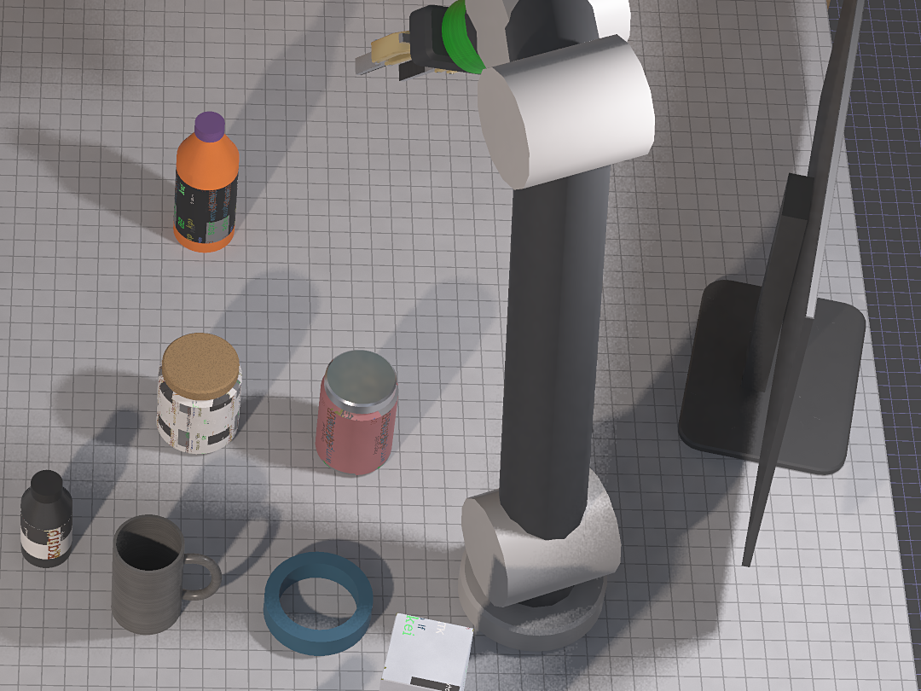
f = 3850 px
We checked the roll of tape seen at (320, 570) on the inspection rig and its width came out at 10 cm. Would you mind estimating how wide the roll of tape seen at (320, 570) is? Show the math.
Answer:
Real span ~ 10.0 cm (from the question)
There's nothing to calculate: the width is 10.0 cm.
